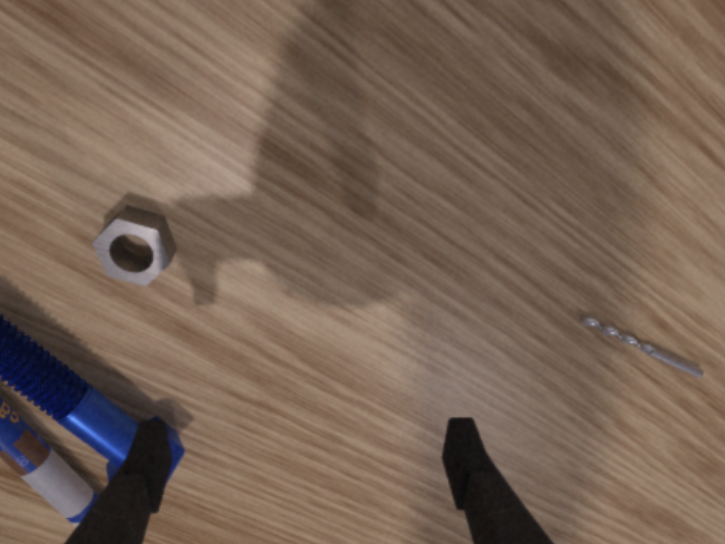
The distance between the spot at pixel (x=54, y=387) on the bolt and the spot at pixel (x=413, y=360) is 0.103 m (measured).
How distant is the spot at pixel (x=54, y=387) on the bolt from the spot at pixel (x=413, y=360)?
0.103 m.
